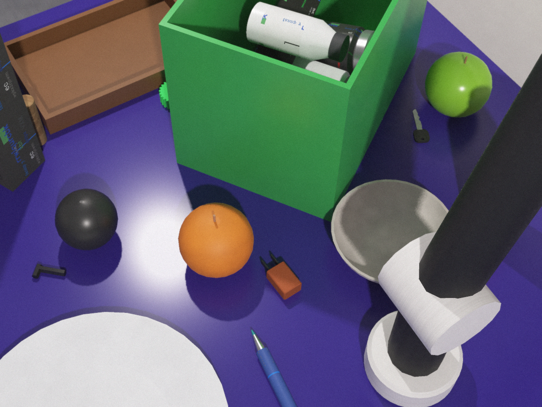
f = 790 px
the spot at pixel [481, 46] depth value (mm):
1302
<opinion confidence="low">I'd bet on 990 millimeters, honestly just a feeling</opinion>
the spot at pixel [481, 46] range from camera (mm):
1302
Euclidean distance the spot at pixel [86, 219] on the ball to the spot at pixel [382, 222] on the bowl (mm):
329
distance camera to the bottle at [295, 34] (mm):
857
